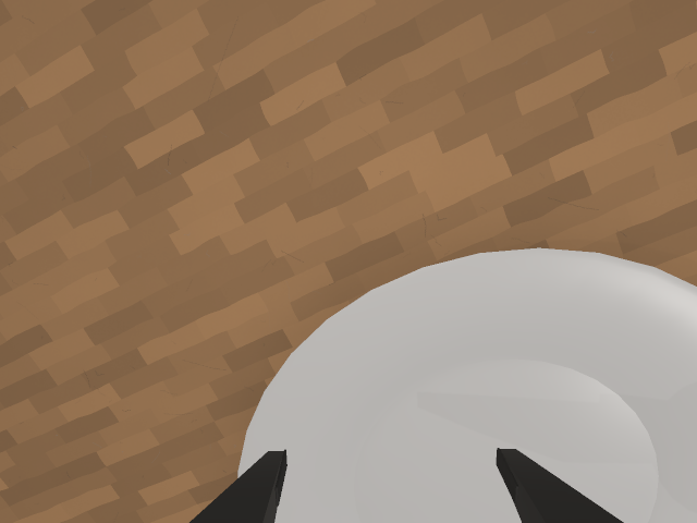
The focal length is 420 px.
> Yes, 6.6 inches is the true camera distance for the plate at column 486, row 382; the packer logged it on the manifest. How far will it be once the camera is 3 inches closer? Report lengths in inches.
3.6 inches
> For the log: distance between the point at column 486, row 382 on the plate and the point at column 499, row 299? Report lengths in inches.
1.6 inches
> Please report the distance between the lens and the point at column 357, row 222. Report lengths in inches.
6.2 inches
